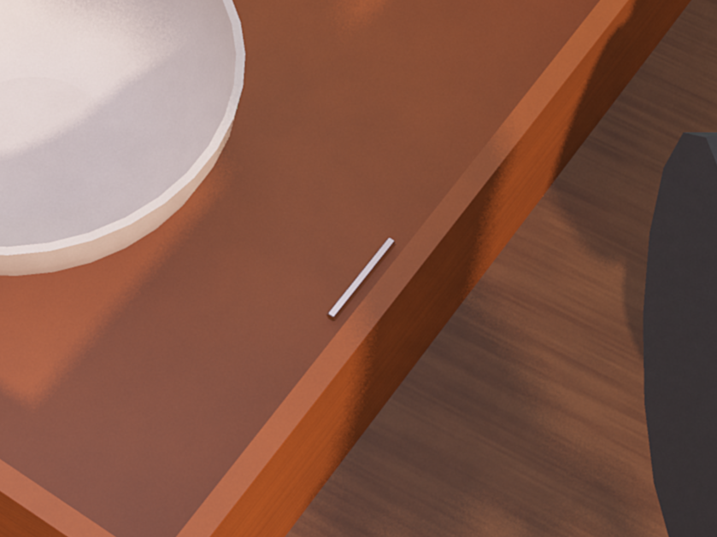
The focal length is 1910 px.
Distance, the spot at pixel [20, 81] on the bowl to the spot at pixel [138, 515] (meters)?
0.176

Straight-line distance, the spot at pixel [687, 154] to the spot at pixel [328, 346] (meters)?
0.233

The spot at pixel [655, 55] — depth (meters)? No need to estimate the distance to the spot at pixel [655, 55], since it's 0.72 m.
0.72

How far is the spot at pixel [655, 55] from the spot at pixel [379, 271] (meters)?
0.144

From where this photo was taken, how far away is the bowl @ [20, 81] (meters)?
0.691

